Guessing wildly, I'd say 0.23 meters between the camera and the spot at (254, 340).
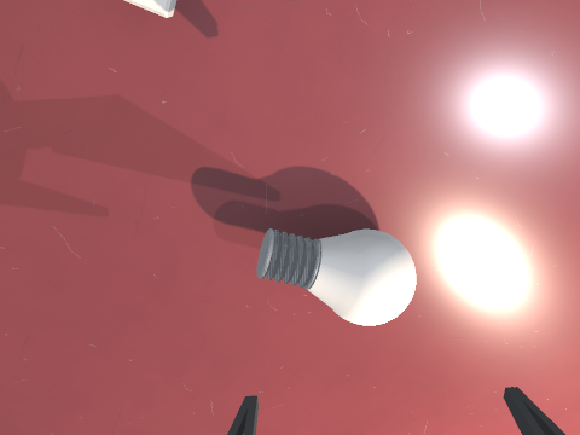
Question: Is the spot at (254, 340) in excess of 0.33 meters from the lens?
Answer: No

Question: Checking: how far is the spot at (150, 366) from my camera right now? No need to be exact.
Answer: ~0.27 meters

